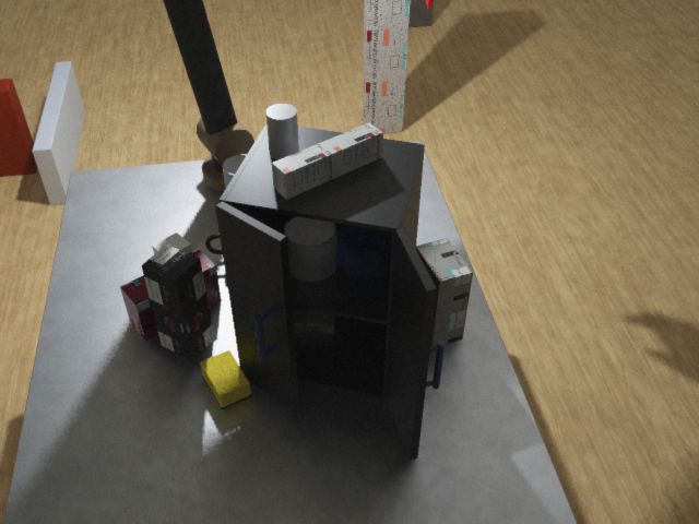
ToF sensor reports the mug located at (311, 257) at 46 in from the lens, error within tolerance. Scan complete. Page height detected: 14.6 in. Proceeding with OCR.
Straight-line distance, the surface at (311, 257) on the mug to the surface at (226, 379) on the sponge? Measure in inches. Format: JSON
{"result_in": 10.5}

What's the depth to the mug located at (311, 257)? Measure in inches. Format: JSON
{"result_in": 46}

